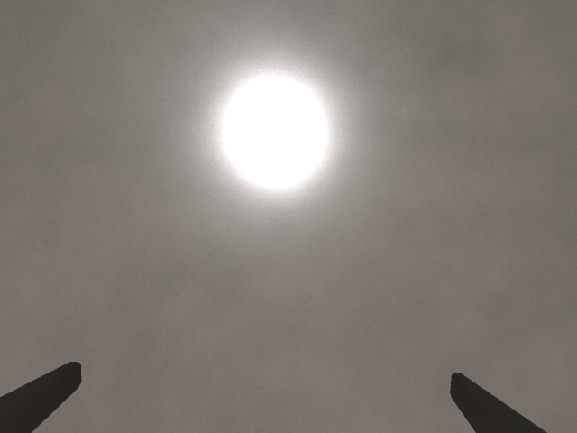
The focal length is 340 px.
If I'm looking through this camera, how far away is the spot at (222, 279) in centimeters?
Approx. 11.3 cm.
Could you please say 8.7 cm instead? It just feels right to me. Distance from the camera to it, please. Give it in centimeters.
Approx. 11.3 cm.
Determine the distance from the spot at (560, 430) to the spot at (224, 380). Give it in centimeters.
Approx. 11.1 cm.
